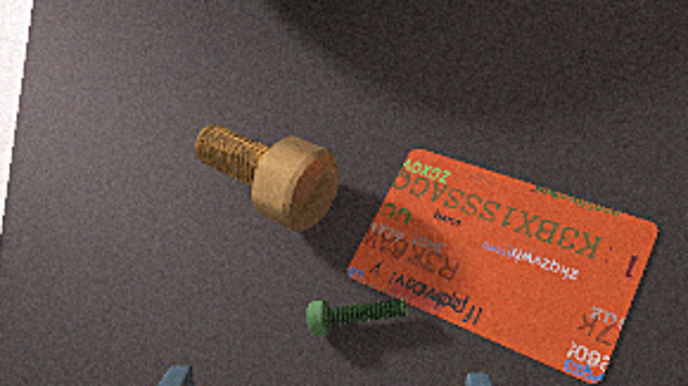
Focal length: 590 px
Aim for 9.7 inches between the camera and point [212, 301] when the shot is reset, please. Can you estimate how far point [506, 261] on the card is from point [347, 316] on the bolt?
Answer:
2.1 inches.
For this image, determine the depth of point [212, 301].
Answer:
8.4 inches.
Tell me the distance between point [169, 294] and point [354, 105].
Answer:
4 inches.
